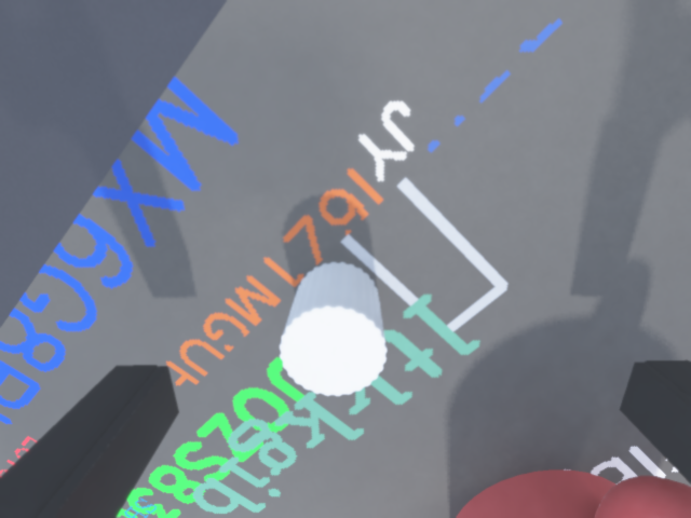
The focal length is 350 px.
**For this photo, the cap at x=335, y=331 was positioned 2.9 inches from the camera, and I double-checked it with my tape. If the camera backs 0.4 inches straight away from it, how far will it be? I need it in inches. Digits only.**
3.3

